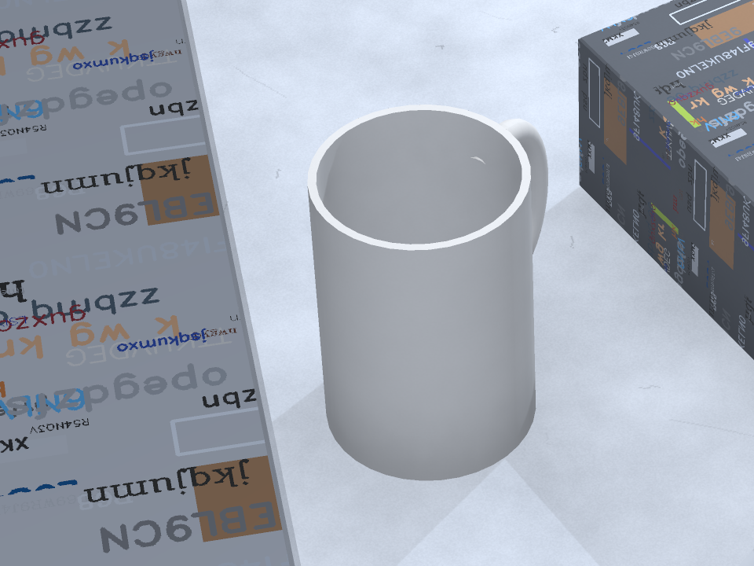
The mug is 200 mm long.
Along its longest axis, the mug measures 200 mm.
